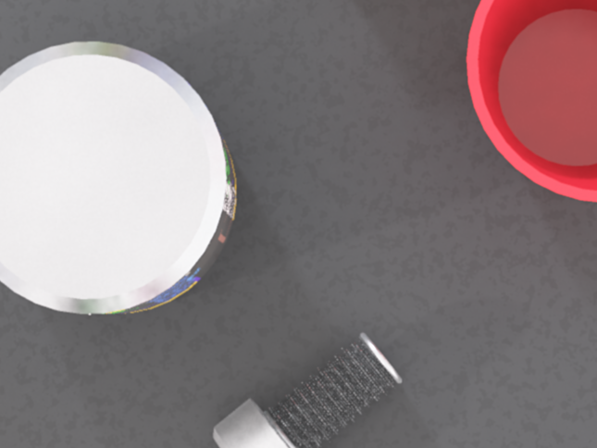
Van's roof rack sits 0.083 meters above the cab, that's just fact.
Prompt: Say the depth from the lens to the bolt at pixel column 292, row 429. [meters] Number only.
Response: 0.81

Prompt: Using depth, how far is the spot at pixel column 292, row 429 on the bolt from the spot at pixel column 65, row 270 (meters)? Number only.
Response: 0.116

